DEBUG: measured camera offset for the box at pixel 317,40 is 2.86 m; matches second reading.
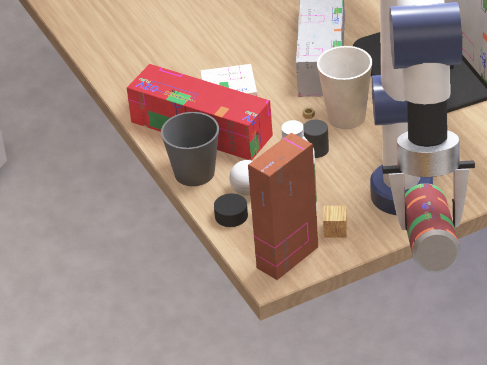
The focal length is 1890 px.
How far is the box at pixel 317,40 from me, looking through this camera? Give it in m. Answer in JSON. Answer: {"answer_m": 2.86}
